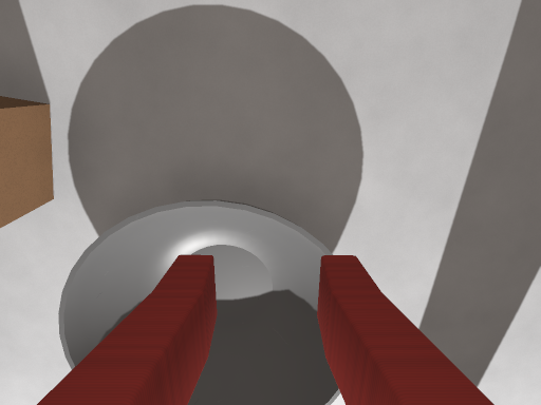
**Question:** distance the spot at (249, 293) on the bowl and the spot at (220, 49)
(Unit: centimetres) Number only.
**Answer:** 17.1

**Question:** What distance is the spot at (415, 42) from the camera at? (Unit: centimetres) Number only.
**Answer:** 20.5

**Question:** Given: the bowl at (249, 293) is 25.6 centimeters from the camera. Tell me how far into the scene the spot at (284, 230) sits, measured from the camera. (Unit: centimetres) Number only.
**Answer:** 20.9

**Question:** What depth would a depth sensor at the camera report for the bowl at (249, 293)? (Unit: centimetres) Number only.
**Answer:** 25.6

